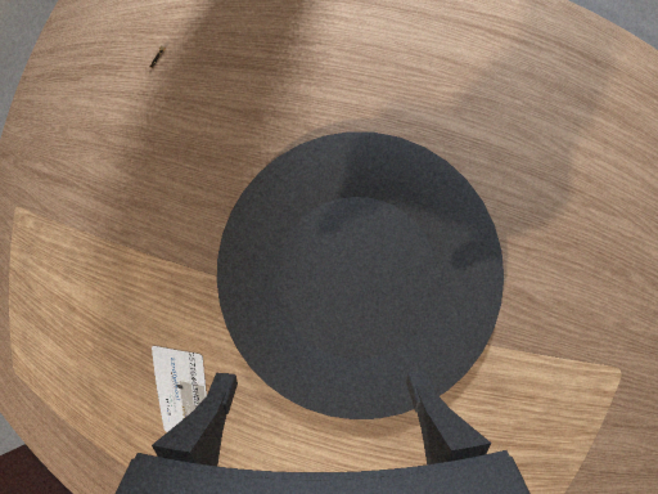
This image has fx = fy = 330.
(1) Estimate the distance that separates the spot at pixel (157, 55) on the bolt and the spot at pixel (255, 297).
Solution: ~9.5 inches
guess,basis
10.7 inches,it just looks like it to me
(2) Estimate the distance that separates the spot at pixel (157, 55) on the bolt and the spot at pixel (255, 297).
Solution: ~9.5 inches
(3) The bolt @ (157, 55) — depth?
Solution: ~9.8 inches
